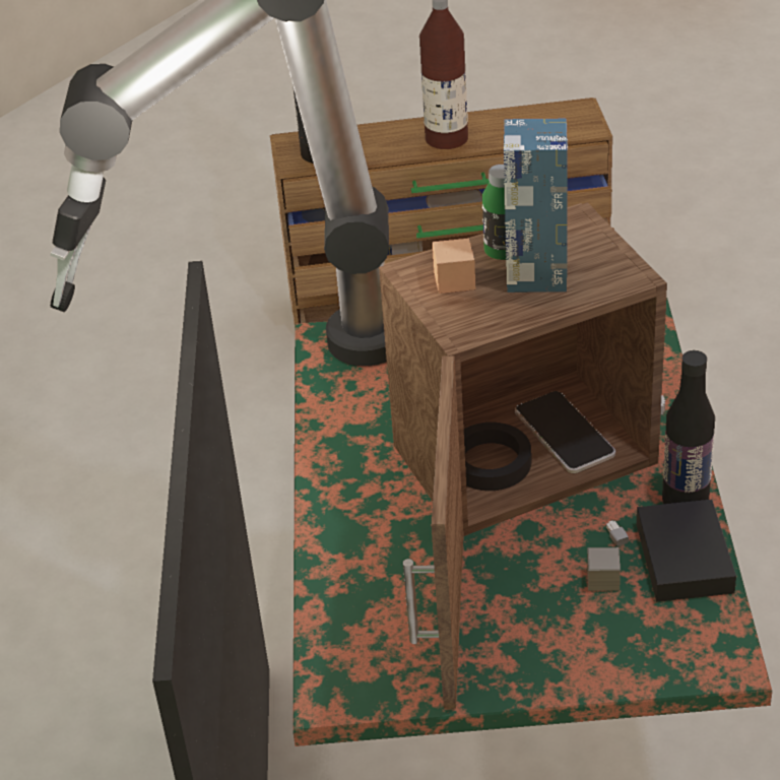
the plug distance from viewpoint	2.2 m
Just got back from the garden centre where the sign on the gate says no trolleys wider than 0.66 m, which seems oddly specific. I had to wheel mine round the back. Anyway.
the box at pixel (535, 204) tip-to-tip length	0.2 m
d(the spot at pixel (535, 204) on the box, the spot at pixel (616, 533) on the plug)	0.4 m
